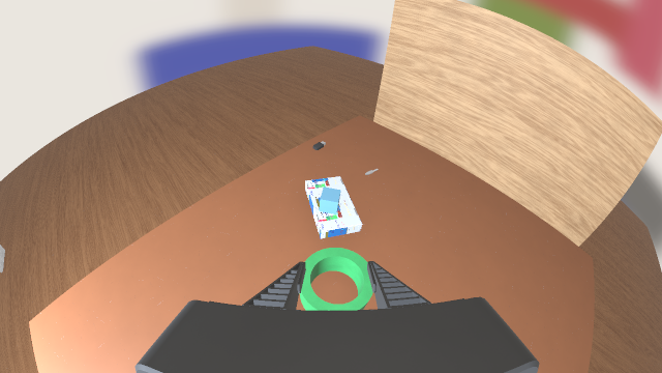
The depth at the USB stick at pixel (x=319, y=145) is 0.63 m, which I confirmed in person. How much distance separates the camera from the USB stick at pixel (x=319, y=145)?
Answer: 0.63 m
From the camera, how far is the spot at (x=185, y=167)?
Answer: 1.85 m
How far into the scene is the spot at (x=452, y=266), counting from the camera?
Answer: 0.4 m
